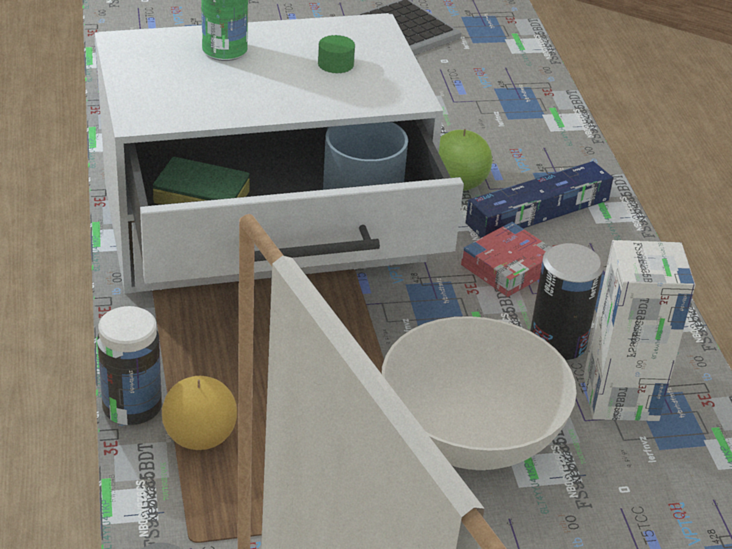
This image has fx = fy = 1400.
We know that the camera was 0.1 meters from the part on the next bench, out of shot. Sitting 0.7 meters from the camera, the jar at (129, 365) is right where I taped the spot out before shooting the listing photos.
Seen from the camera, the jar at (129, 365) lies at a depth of 0.7 meters.
